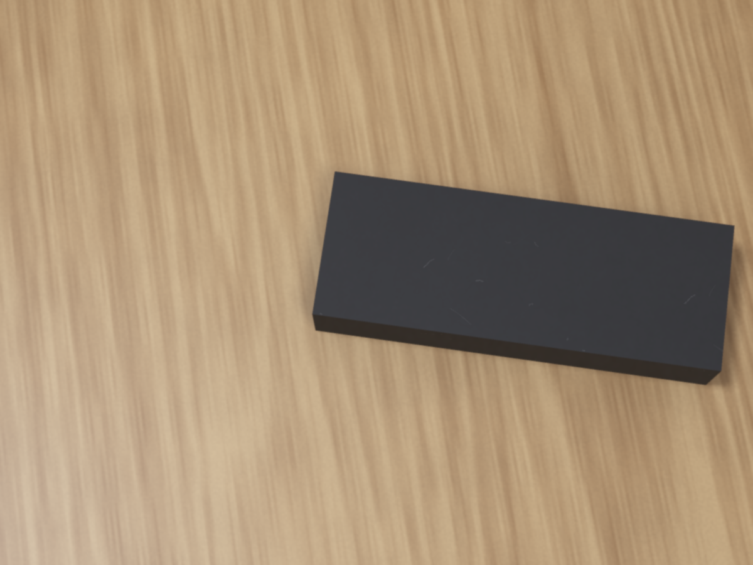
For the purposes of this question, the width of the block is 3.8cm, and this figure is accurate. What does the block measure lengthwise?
9.4cm
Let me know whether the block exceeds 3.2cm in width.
yes
